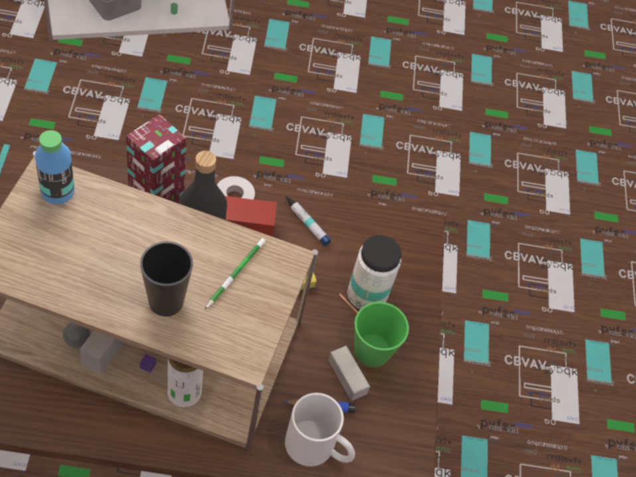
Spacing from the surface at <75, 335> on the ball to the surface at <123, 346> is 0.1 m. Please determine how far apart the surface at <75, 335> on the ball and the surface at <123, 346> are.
0.1 m.
